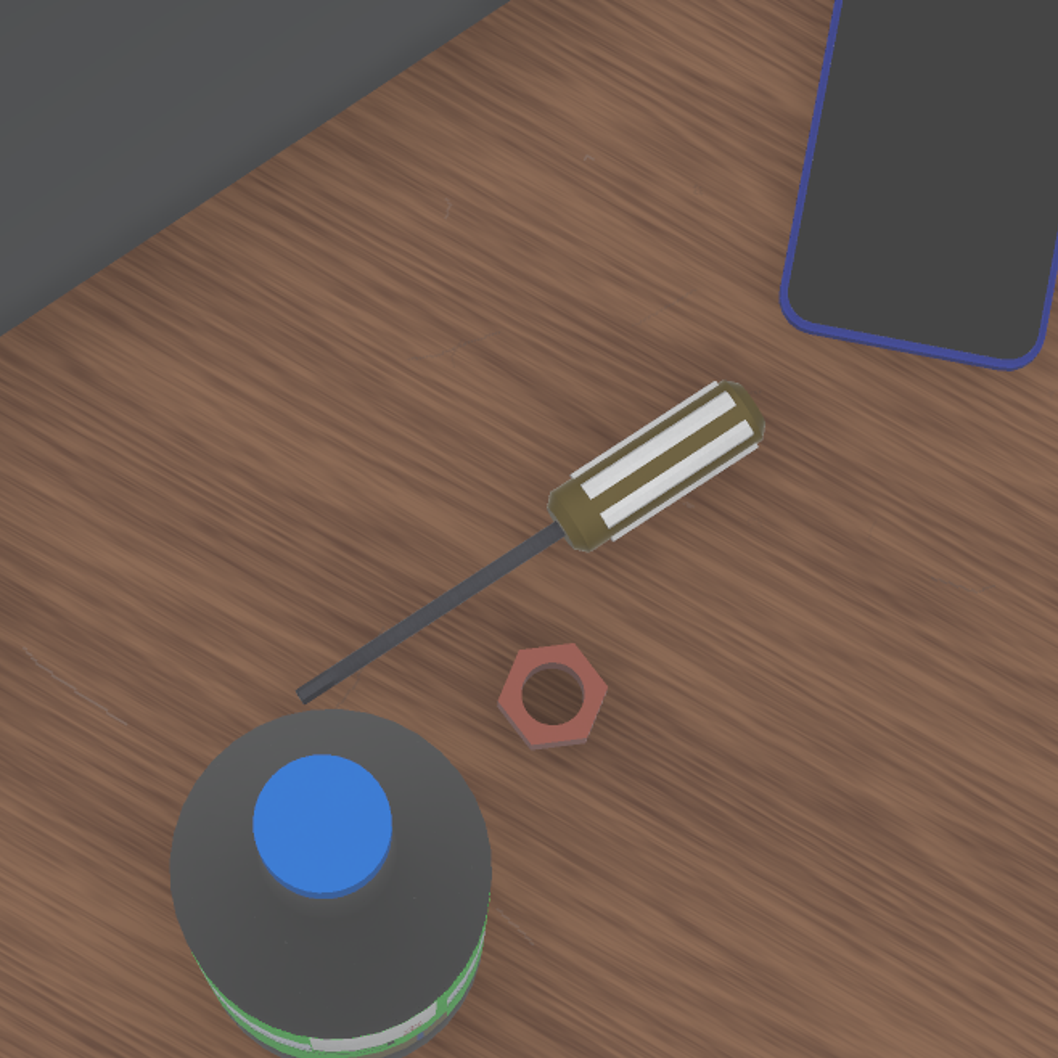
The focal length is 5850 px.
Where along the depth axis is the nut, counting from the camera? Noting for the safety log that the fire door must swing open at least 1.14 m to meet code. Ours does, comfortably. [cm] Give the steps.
Actual size: about 2.5 cm
Opposite edges: (508, 678), (596, 715)
Apparent size = sqrt((596 - 508)^2 + (715 - 678)^2) = 95 px
Distance from the camera = focal length * actual size / apparent size = 5850 * 2.5 / 95 = 153.9 cm
